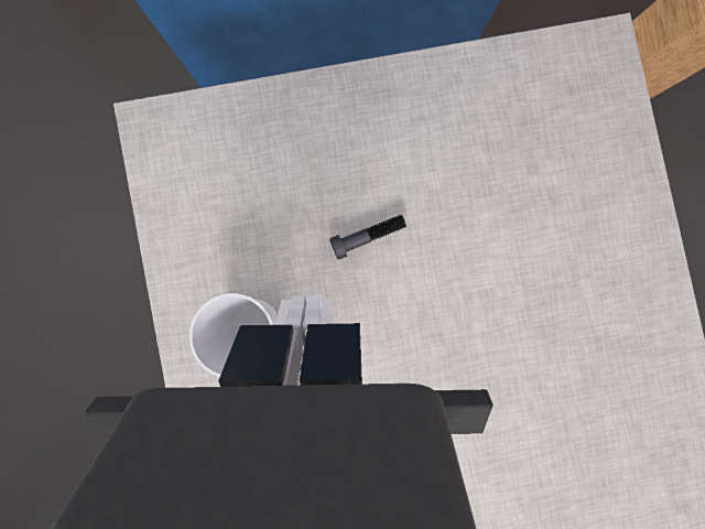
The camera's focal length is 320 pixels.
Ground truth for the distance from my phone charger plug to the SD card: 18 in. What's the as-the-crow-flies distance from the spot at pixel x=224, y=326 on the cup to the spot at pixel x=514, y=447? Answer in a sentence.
A straight line from the spot at pixel x=224, y=326 on the cup to the spot at pixel x=514, y=447 would be 16.4 in long.
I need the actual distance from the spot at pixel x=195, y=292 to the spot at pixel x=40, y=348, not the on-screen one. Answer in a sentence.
The 3D distance between the spot at pixel x=195, y=292 and the spot at pixel x=40, y=348 comes to 56.5 in.
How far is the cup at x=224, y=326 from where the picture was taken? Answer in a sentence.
The camera is separated from the cup at x=224, y=326 by 15.7 in.
